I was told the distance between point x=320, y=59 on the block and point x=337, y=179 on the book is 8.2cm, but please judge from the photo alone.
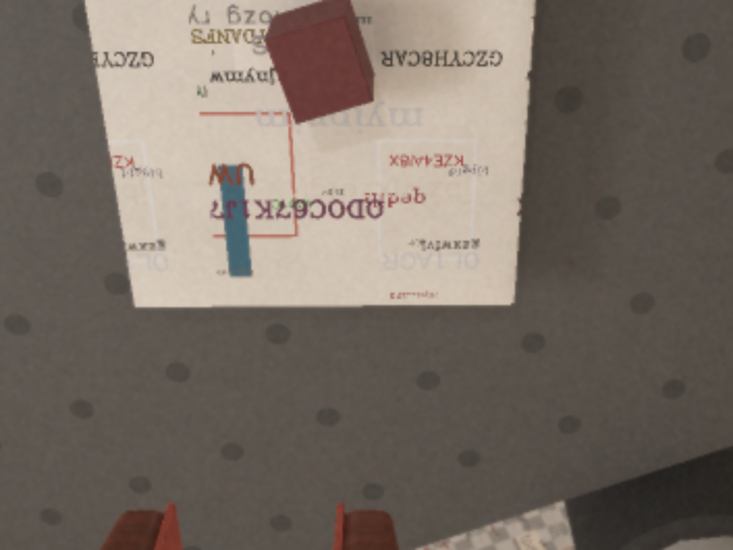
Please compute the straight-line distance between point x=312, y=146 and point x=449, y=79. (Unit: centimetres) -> 4.4cm.
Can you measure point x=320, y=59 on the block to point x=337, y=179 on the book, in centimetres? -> 5cm.
